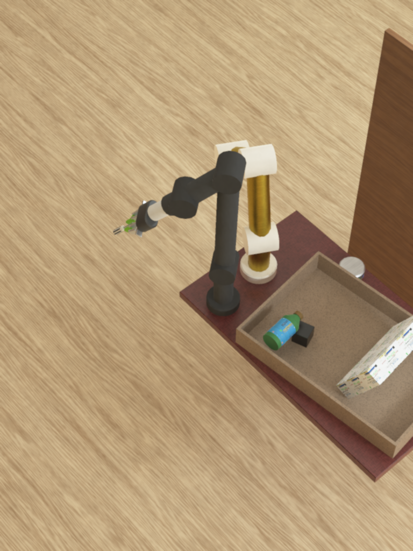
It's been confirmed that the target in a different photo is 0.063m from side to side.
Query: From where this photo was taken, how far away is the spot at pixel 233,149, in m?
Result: 3.6m.
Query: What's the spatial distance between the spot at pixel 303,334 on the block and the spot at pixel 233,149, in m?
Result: 0.6m.
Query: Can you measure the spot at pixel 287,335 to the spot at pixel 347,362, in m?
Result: 0.2m.
